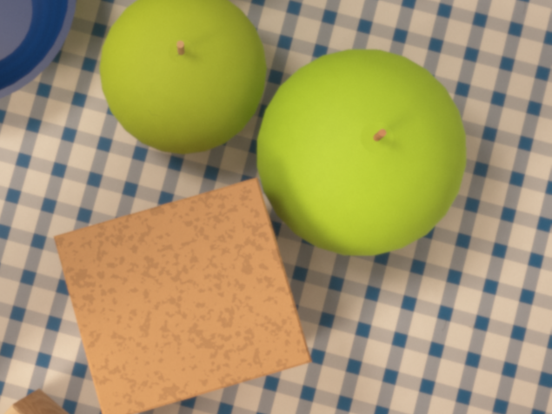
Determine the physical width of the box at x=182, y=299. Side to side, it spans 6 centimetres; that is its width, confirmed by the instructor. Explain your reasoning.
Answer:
Real span = 6.0 cm (as stated)
There's nothing to calculate: the width is 6.0 cm.
